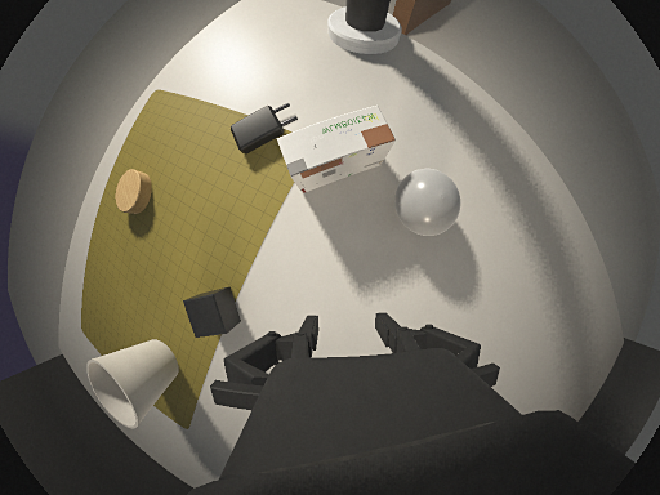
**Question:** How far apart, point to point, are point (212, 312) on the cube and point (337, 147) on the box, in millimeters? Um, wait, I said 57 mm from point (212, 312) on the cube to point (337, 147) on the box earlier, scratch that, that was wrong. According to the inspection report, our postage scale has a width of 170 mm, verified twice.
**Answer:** 166

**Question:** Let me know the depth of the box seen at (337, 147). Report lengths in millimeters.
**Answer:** 149

